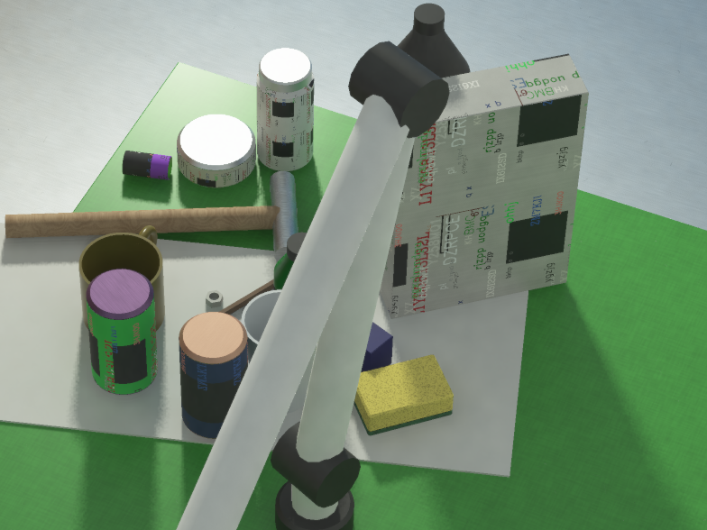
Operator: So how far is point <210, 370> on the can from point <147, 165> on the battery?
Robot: 0.4 m
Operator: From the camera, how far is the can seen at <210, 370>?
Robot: 2.6 m
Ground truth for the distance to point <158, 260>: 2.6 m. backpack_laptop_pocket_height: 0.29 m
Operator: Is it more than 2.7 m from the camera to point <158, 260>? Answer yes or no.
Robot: no
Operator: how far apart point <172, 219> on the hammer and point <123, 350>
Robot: 0.2 m
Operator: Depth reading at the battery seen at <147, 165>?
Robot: 2.7 m
